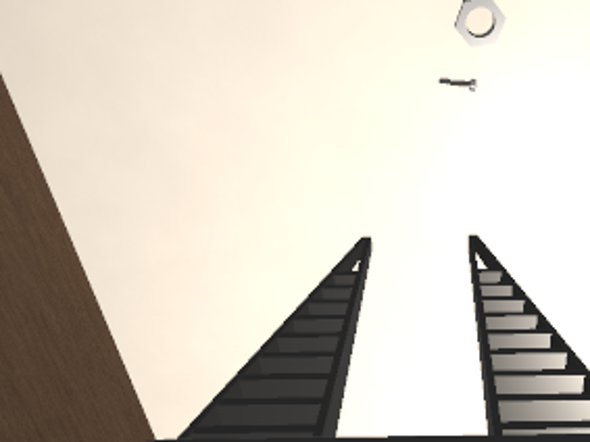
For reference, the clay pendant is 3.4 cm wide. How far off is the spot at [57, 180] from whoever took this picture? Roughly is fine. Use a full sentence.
The distance from the camera to the spot at [57, 180] is 50 cm.
